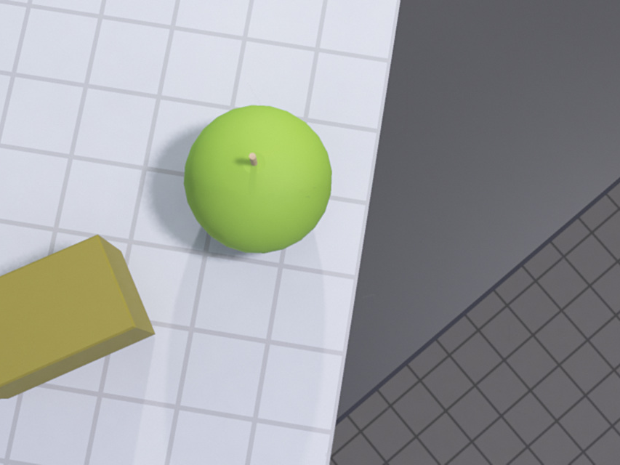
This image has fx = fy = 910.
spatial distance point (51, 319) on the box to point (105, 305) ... 21 millimetres.
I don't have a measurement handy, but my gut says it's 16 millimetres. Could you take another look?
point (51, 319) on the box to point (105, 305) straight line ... 21 millimetres.
